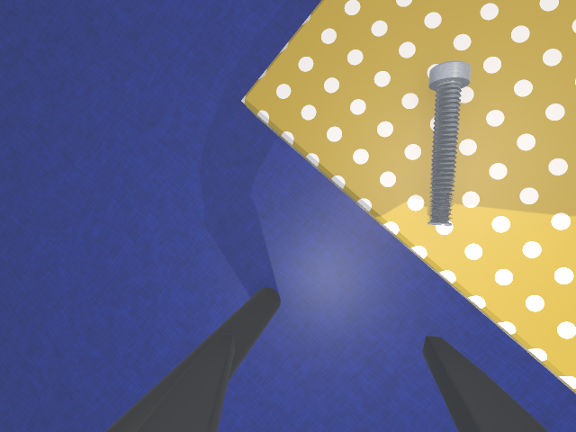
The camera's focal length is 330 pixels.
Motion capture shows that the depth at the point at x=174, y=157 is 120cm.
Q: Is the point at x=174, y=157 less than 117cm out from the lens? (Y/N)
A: N.
